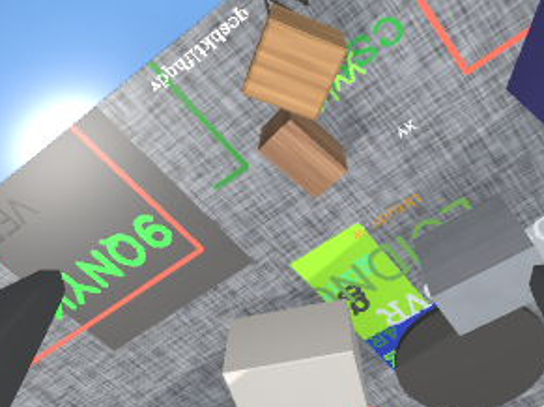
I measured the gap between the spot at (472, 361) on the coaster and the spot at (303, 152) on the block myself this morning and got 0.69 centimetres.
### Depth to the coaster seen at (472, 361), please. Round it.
around 31 centimetres

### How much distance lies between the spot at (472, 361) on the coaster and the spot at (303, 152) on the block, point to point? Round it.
It looks closer to 18 centimetres, so I'd double-check that 0.69 centimetres.

